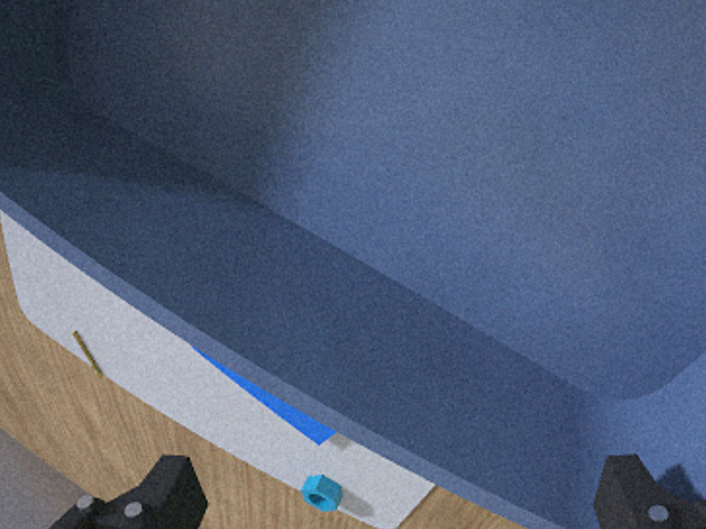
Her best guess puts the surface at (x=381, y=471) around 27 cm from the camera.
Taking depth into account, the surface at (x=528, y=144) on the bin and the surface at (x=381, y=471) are 17 cm apart.
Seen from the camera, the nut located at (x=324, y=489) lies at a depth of 24 cm.
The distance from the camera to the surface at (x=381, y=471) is 22.5 cm.
